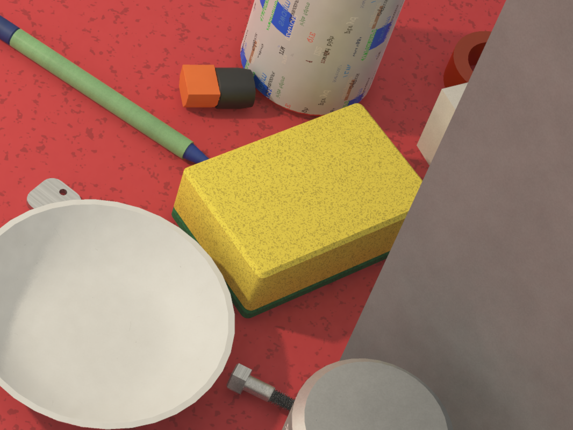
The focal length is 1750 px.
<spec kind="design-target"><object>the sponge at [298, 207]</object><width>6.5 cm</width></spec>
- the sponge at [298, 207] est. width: 7.9 cm
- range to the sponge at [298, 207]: 85 cm
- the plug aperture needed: 2.1 cm
